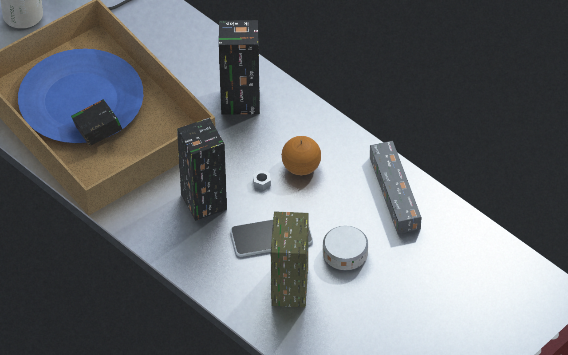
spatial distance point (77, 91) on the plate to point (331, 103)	1.3 metres
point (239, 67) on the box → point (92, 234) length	1.2 metres
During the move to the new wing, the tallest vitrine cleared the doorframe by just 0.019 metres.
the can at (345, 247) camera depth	4.5 metres
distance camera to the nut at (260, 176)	4.6 metres
